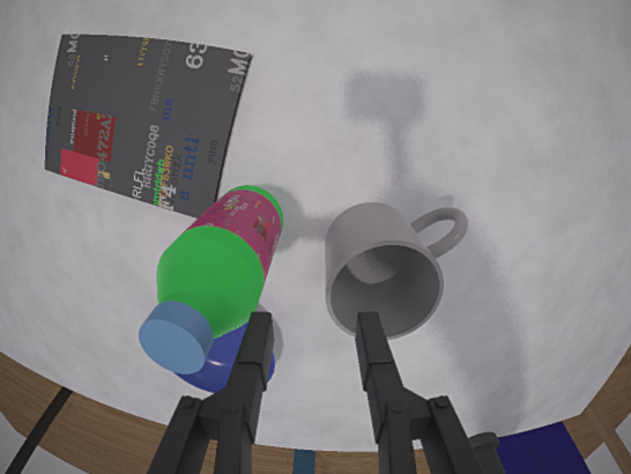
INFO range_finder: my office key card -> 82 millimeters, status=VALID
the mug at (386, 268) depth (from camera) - 263 millimeters
